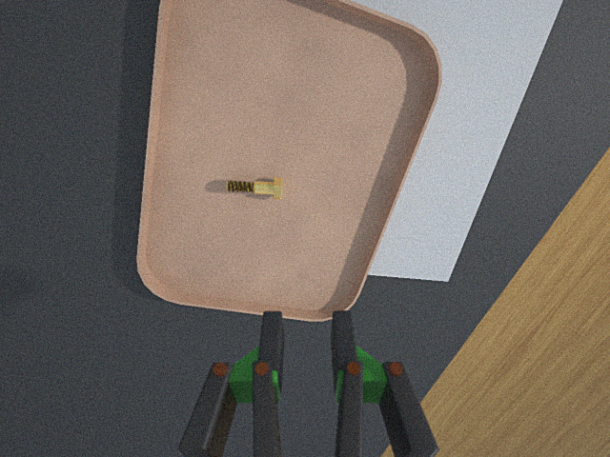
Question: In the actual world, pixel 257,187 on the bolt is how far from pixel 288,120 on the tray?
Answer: Approx. 5.5 cm

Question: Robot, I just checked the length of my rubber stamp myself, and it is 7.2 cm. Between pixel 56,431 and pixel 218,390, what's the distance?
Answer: Approx. 35.7 cm

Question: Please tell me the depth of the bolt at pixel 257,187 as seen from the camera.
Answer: Approx. 23.7 cm

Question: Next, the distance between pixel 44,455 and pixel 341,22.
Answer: Approx. 51.1 cm

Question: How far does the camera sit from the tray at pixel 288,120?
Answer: Approx. 23.3 cm

